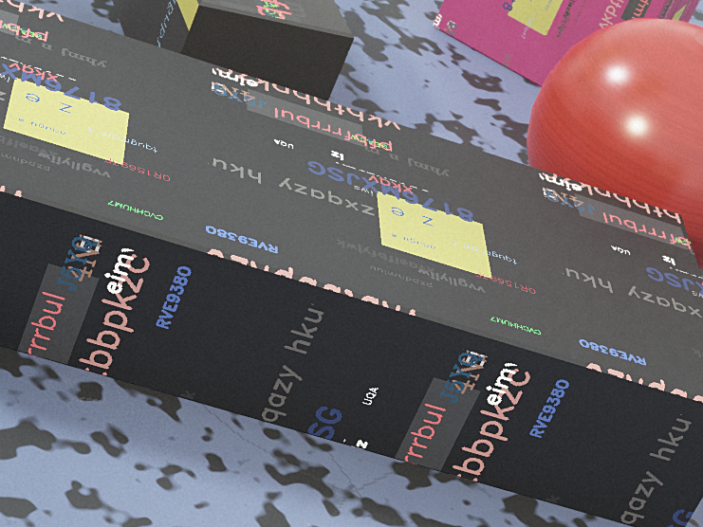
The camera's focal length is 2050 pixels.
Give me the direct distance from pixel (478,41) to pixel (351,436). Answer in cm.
24.4 centimeters

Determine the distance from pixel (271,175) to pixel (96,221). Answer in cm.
5.6 centimeters

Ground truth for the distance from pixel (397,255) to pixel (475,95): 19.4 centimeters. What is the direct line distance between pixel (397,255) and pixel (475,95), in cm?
19.4 centimeters

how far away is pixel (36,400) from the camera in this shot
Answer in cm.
42.9 centimeters

